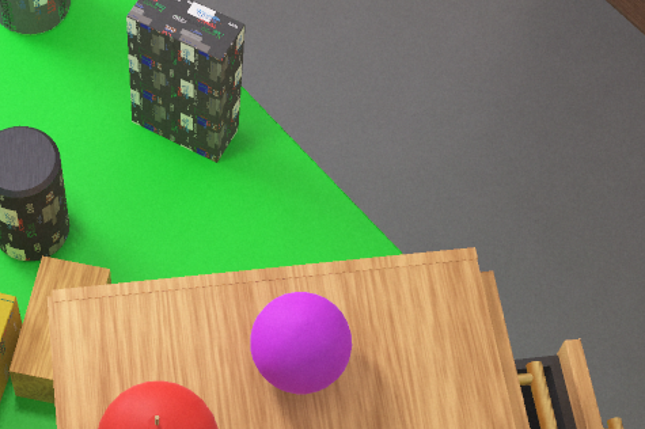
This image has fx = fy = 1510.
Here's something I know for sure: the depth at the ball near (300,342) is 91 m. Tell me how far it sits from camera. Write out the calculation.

91 m can't be right, so I'll go by the picture.
True span ≈ 6.0 cm
Endpoints: (250, 342), (351, 342)
Apparent span = 351 - 250 = 101 px
Distance = focal length · true span / apparent span = 1510 · 6.0 / 101 = 89.7 cm
